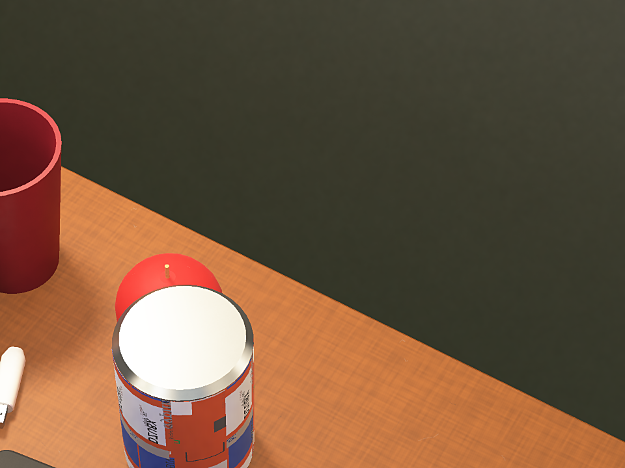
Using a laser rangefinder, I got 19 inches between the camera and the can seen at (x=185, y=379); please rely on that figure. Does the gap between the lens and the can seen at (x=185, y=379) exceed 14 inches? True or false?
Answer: True
